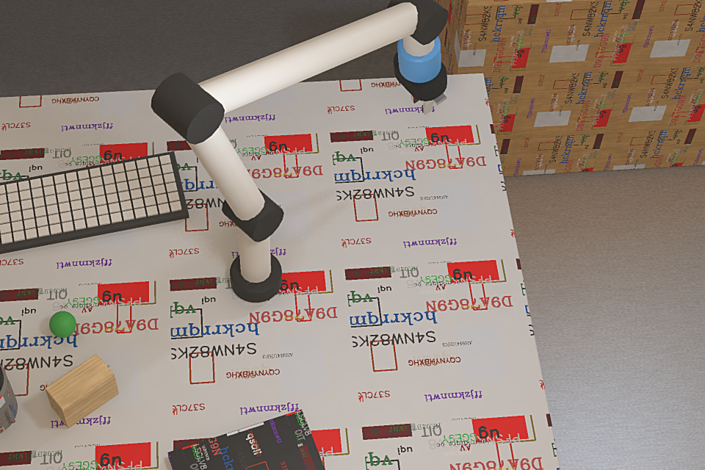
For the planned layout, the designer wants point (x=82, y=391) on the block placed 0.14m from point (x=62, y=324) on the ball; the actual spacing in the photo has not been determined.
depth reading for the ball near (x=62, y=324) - 1.95m
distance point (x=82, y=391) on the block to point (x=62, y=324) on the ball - 0.13m
